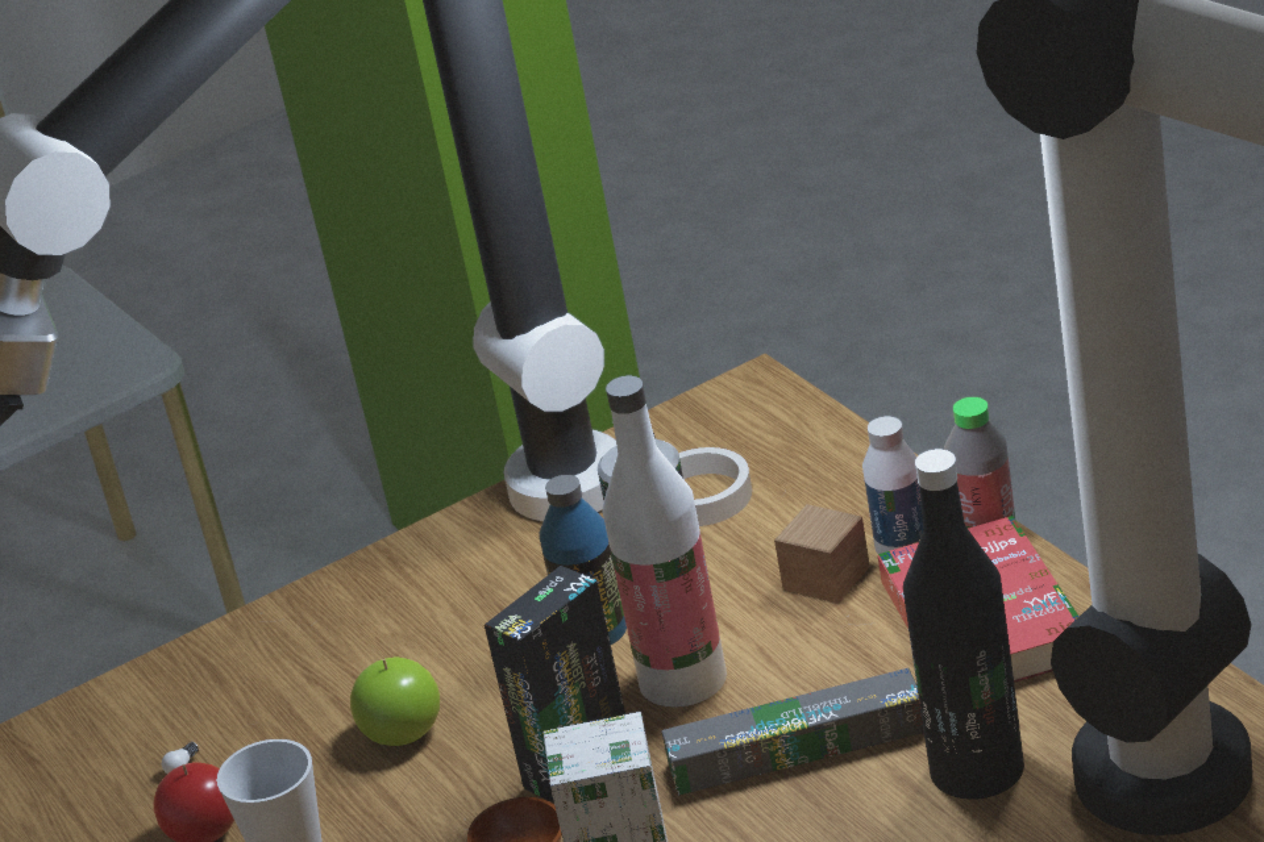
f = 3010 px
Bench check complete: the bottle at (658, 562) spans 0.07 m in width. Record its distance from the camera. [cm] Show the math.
Real size = 7.0 cm (given)
Edges: (611, 549), (699, 532)
Size in the image = sqrt((699 - 611)^2 + (549 - 532)^2) = 90 px
Depth = focal length * real size / size in the image = 3010 * 7.0 / 90 = 234.1 cm
